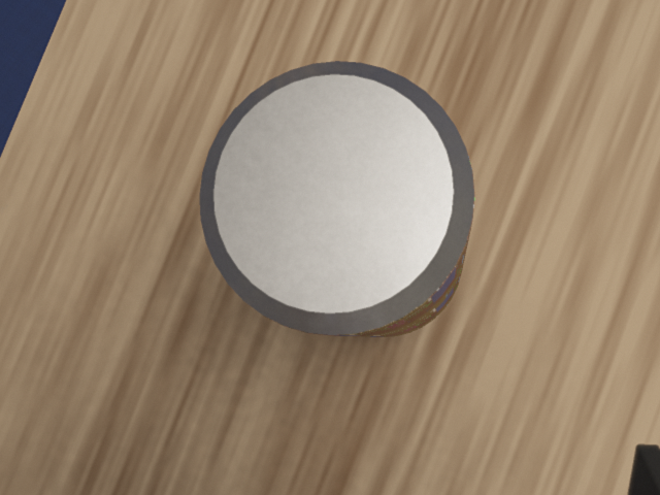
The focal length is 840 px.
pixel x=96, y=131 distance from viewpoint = 30.8 cm
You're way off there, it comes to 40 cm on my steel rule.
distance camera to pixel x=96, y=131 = 40 cm
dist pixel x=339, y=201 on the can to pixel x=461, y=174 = 3 cm
